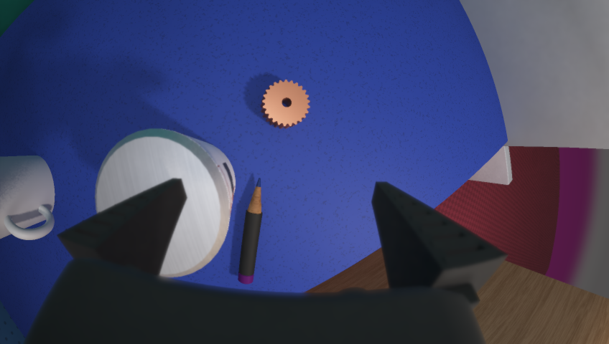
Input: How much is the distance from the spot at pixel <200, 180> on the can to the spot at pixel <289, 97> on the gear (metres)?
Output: Around 0.121 metres
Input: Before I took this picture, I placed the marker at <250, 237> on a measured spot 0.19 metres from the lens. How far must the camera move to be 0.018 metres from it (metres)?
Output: 0.172 metres
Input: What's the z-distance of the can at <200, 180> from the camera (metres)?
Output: Around 0.09 metres
